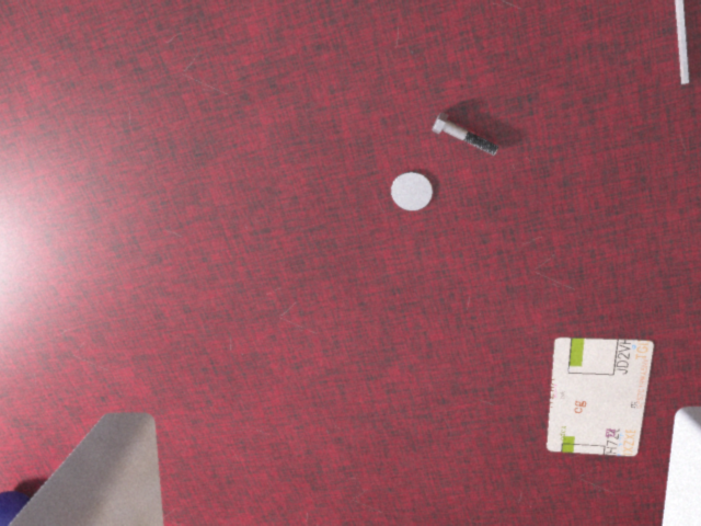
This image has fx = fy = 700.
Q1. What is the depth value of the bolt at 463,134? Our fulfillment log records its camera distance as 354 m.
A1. About 354 mm, going by the photo. Is 354 m a typo?

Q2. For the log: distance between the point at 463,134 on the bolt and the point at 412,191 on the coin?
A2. 43 mm

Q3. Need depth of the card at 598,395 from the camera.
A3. 421 mm

